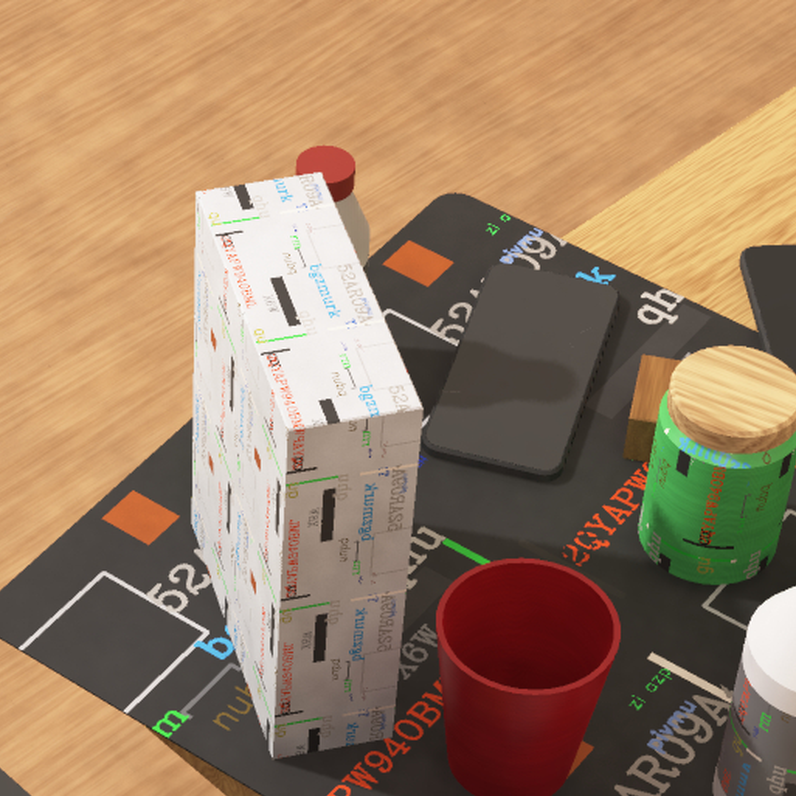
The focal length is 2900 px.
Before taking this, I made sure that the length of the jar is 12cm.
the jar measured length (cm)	12
